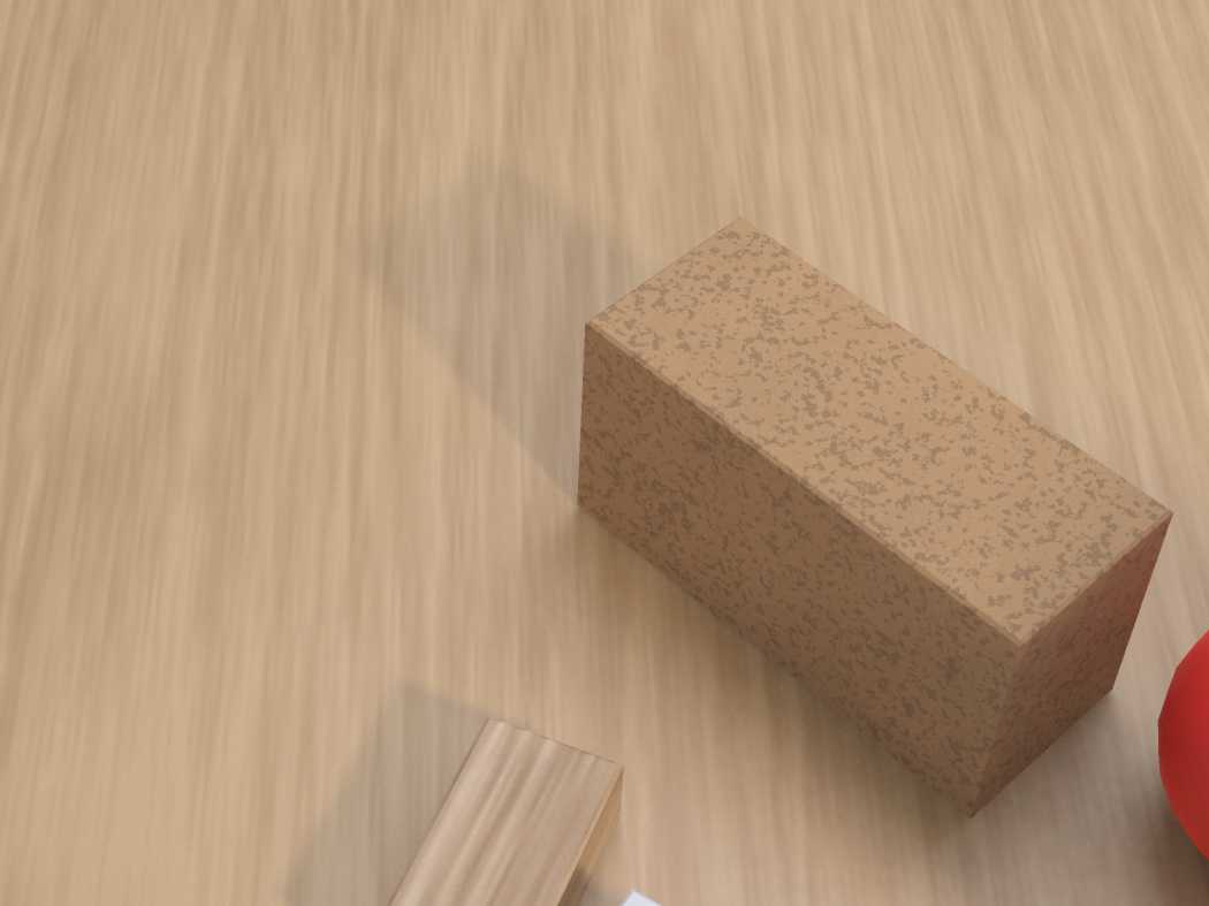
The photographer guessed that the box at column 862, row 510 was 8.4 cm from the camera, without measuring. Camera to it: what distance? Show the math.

Actual span ≈ 13.0 cm
Opposite edges: (616, 301), (1106, 693)
Span in the image = √((1106 - 616)² + (693 - 301)²) = 628 px
Focal length ≈ 2330 px
Distance from the camera = focal length · actual span / span in the image = 2330 · 13.0 / 628 = 48.2 cm
